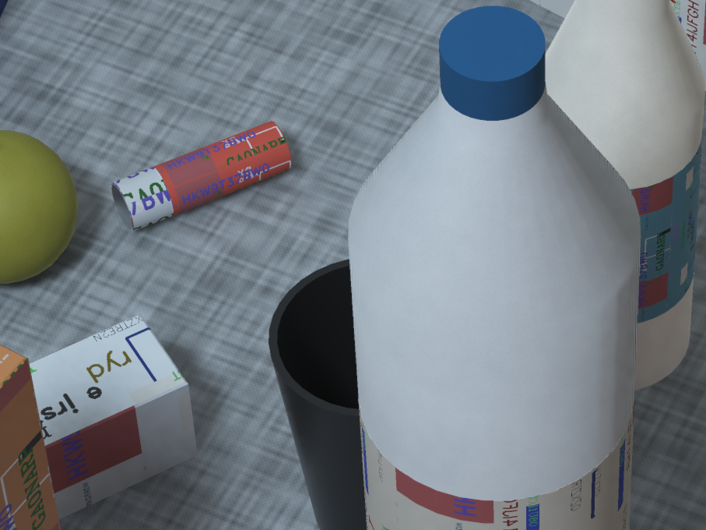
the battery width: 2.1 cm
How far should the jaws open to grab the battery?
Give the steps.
Actual size ≈ 2.1 cm (given)
No estimate is needed, so the answer is 2.1 cm.
